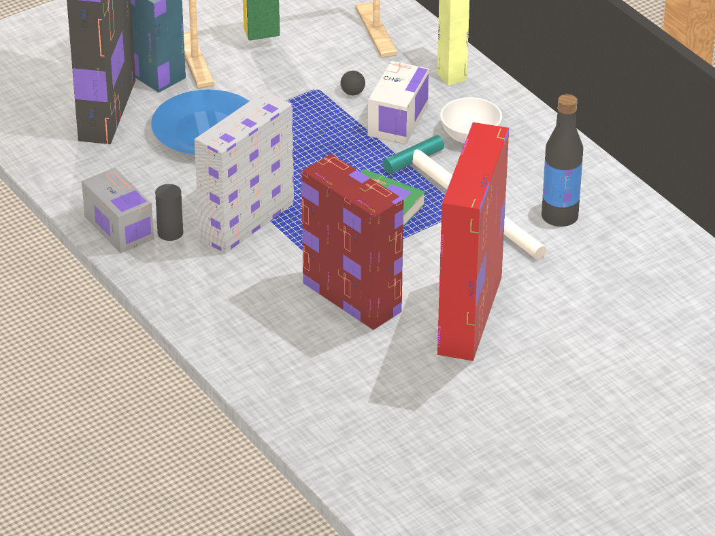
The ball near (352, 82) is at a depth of 14.7 feet.
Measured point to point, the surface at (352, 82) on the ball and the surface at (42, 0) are 6.3 feet apart.
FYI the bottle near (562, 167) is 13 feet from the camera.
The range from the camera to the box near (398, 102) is 13.6 feet.
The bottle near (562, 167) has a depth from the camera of 13 feet.
